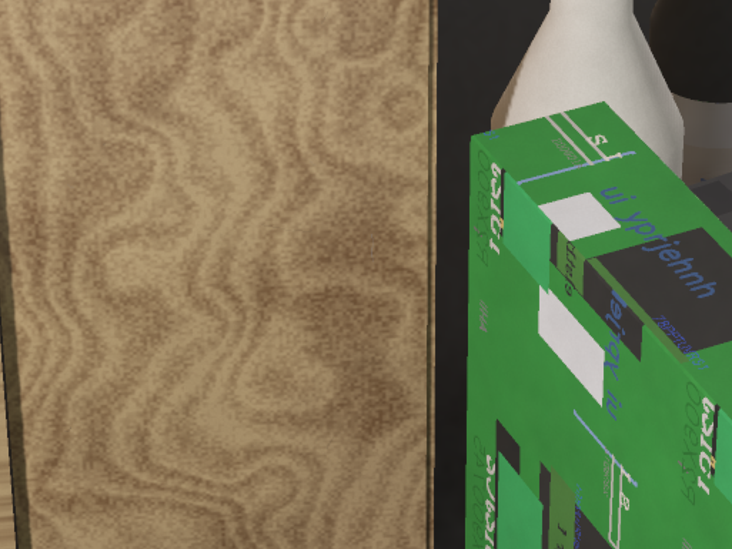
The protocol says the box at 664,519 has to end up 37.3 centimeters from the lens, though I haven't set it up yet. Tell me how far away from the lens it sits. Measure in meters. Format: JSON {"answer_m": 1.198}
